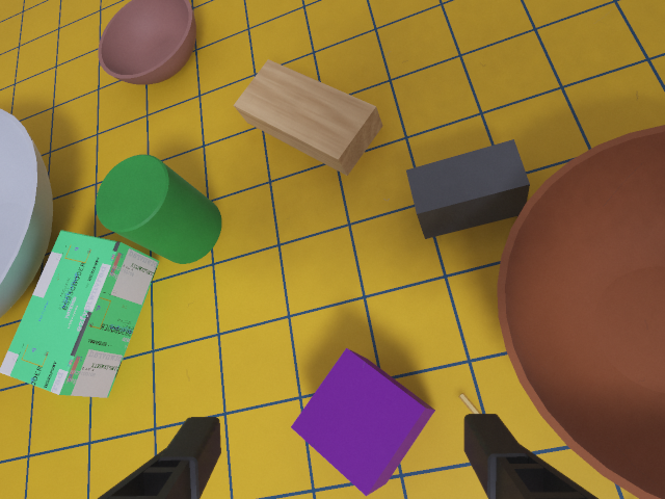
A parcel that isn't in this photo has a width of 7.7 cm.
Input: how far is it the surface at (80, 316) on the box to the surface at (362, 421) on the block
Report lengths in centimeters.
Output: 17.3 cm
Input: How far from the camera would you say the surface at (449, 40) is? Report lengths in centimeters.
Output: 30.3 cm
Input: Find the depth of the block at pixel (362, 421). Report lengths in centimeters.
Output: 20.1 cm
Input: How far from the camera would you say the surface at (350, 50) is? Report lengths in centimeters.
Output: 32.4 cm
